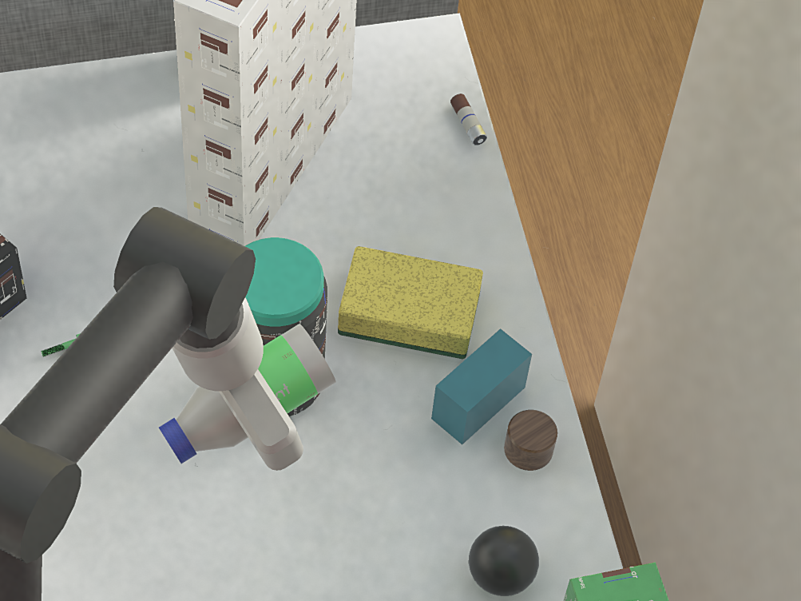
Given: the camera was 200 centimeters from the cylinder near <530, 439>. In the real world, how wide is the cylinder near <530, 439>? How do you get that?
Depth ≈ 200.0 cm (given)
Edges: (506, 434), (555, 446)
Apparent size = √((555 − 506)² + (446 − 434)²) = 50 px
Focal length ≈ 1940 px
True size = depth × apparent size ÷ focal length = 200.0 × 50 ÷ 1940 = 5.2 cm
